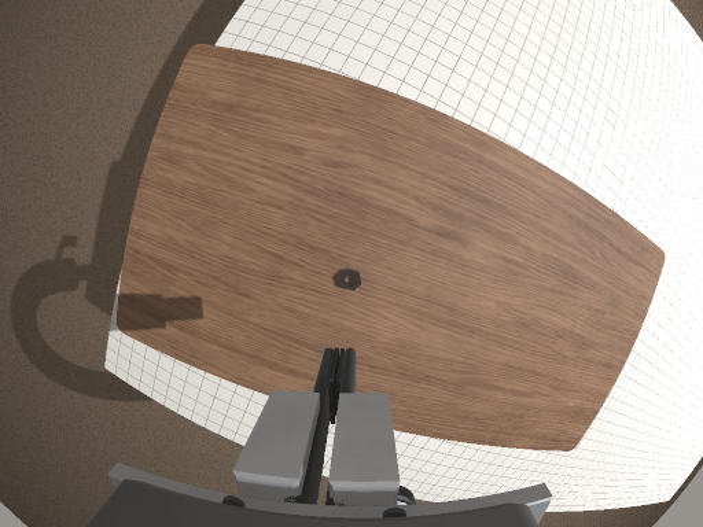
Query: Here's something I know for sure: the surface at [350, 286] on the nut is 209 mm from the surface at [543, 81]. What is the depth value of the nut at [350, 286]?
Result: 202 mm
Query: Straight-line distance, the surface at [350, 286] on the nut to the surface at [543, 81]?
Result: 209 mm
